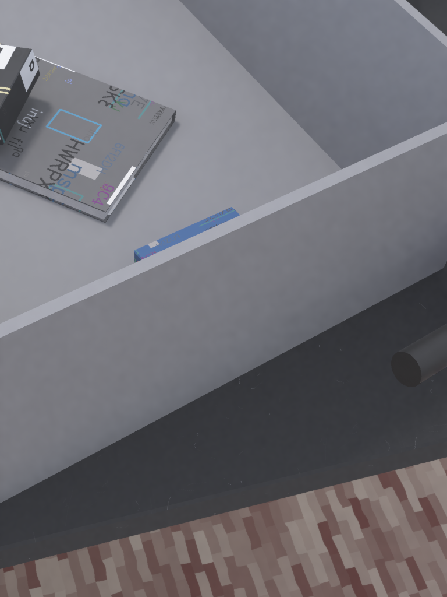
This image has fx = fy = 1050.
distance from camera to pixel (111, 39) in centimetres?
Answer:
approximately 90.9cm
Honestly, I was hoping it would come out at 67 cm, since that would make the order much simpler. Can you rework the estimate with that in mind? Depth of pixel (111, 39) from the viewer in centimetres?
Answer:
approximately 90.9cm
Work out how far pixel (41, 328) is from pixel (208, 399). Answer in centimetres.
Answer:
approximately 20.1cm
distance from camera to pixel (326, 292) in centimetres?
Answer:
approximately 70.4cm
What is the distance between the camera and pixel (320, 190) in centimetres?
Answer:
approximately 59.7cm
